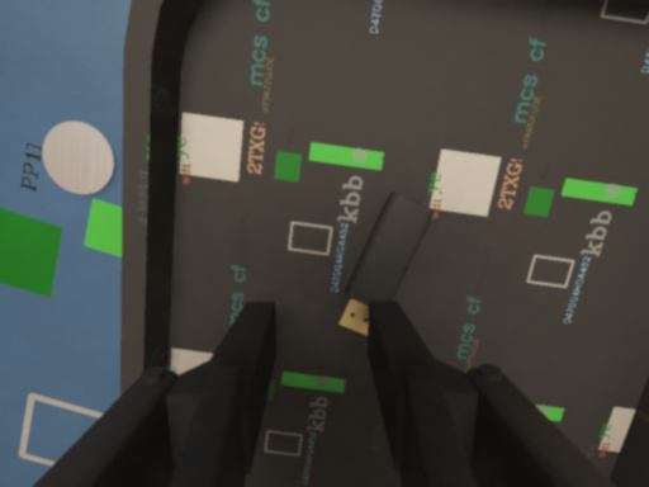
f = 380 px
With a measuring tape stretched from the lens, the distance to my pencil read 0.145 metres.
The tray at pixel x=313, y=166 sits 0.137 metres from the camera.
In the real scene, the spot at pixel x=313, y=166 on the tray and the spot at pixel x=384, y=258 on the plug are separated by 0.041 metres, point to point.
